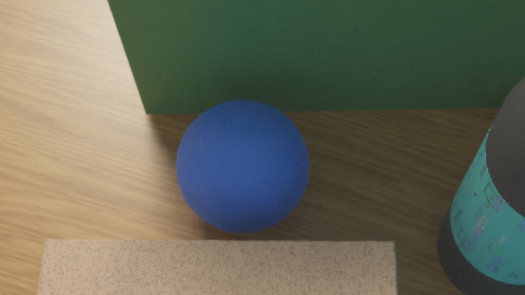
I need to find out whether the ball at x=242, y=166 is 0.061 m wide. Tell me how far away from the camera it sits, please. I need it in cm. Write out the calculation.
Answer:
True span ≈ 6.4 cm
Edges: (176, 166), (308, 166)
Apparent span = 308 - 176 = 132 px
Focal length ≈ 820 px
Distance = focal length · true span / apparent span = 820 · 6.4 / 132 = 39.8 cm
